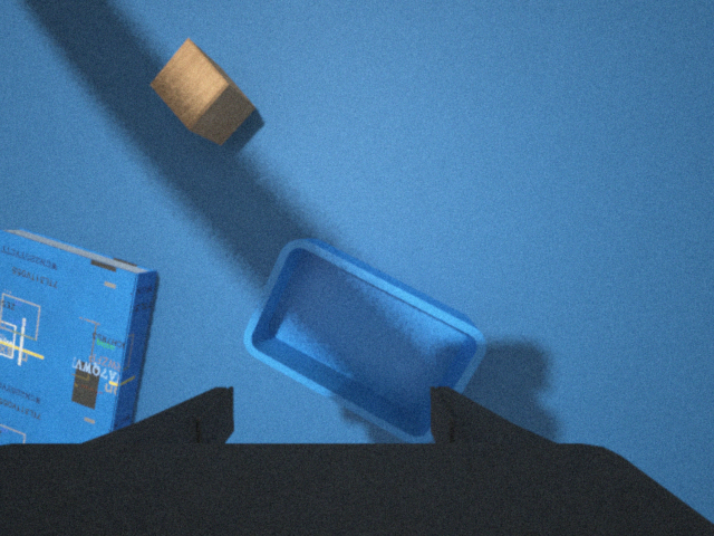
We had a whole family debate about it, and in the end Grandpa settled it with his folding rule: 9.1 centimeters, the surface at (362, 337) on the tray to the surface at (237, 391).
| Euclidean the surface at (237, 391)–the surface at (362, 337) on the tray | 9.1 centimeters |
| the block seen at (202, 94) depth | 14.8 centimeters |
